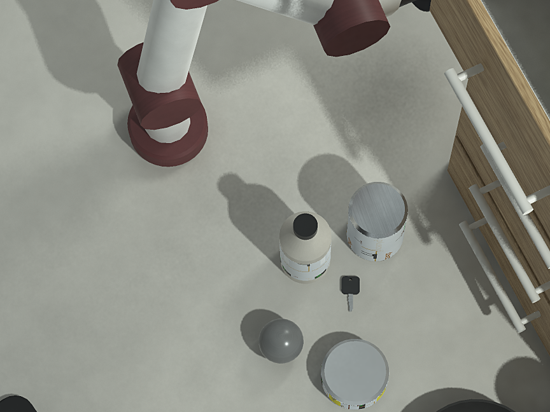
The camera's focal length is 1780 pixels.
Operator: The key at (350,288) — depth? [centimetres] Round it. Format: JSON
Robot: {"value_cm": 229}
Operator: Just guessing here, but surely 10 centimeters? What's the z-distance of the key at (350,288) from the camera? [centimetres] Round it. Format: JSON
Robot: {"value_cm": 229}
